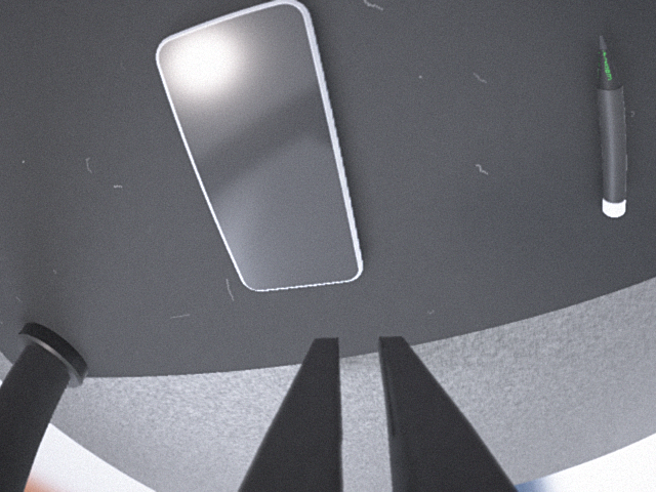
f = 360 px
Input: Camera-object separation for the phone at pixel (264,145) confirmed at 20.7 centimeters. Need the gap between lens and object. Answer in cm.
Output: 20.7 centimeters
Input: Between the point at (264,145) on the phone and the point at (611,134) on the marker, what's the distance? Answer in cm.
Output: Roughly 22.7 centimeters
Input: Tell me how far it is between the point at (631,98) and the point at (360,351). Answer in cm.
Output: Roughly 31.9 centimeters
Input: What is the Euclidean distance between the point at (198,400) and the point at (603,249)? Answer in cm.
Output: Roughly 315.1 centimeters
